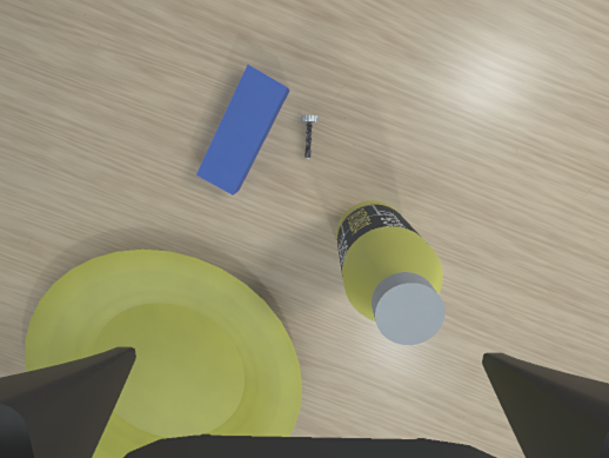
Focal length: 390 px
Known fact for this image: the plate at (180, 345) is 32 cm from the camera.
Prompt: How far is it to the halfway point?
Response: 16 cm

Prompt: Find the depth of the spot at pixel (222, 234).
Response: 30 cm

